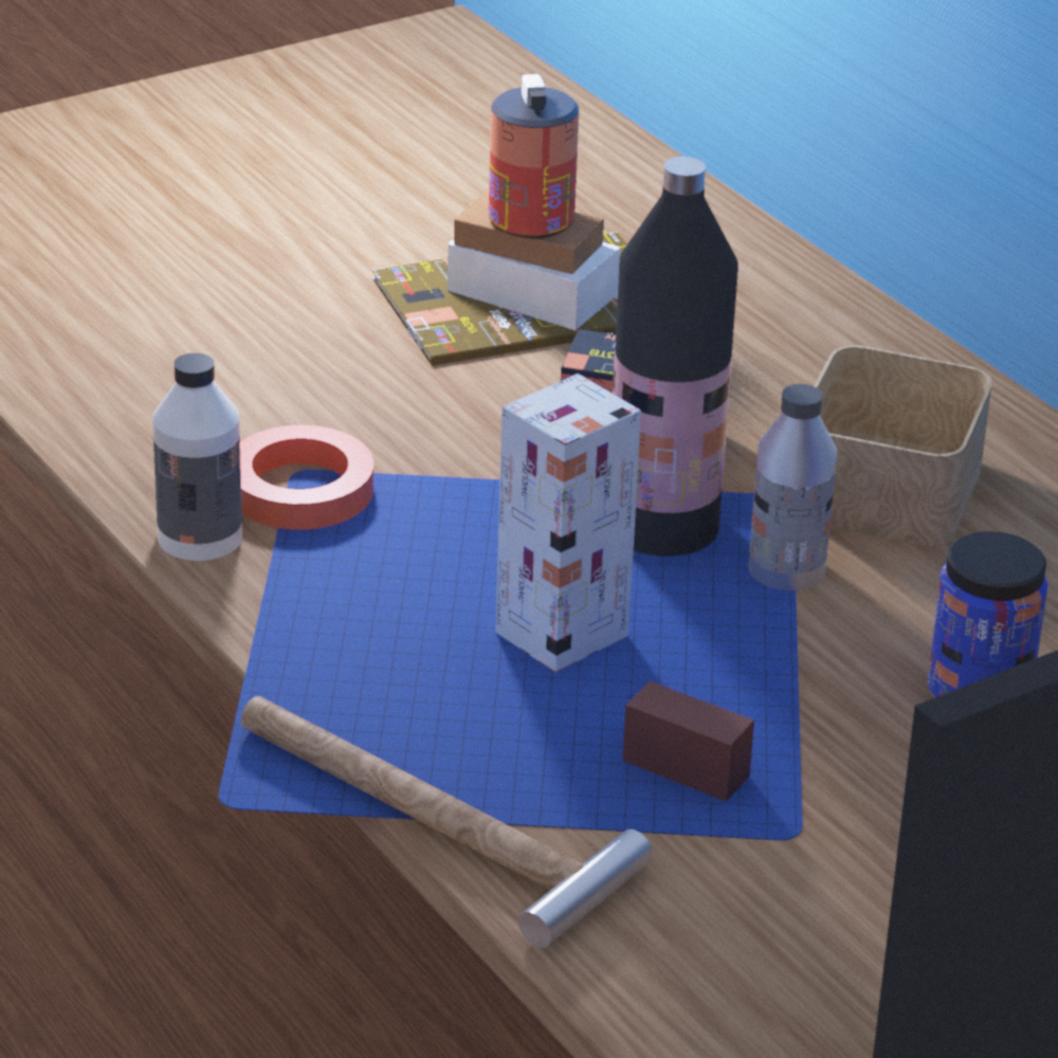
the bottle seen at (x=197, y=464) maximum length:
0.16 meters.
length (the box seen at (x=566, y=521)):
0.21 meters.
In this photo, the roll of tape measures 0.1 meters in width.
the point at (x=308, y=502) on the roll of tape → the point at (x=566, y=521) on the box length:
0.28 meters.
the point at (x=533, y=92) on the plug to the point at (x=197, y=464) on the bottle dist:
0.48 meters.
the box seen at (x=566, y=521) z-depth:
2.17 meters.
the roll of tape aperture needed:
0.1 meters.
